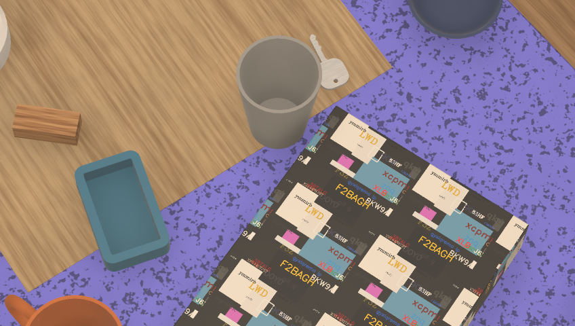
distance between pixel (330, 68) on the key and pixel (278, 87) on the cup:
0.06 m
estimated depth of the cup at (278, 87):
1.76 m
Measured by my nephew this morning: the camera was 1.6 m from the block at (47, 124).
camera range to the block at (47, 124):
1.6 m
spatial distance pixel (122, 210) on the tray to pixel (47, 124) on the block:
0.09 m
